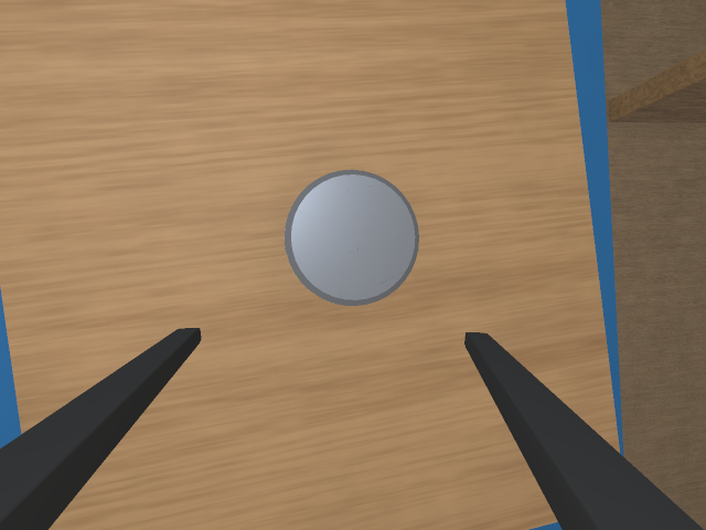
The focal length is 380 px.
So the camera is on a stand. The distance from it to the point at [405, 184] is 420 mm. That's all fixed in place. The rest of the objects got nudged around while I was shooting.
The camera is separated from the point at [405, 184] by 420 mm.
